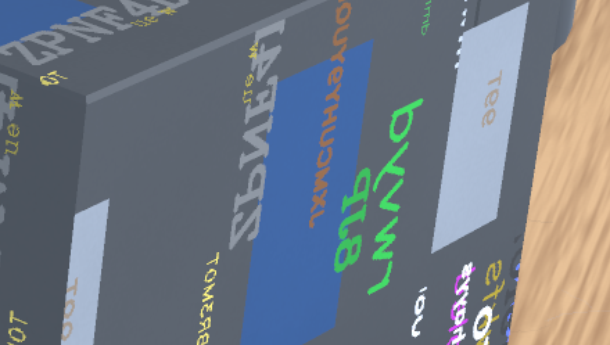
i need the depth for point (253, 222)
575 mm

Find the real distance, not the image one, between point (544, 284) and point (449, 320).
60 mm

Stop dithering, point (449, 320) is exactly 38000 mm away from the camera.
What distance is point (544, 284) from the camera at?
696 mm

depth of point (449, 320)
I think there's been a mix-up: it looks like 639 mm, not 38000 mm.

